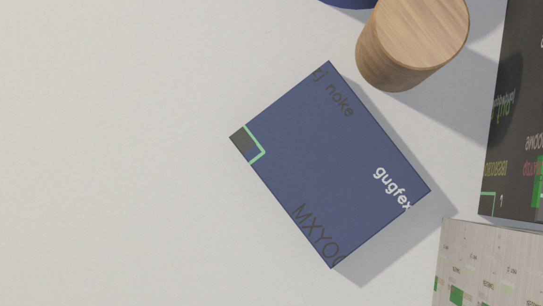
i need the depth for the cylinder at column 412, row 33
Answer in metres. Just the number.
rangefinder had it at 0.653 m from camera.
0.653

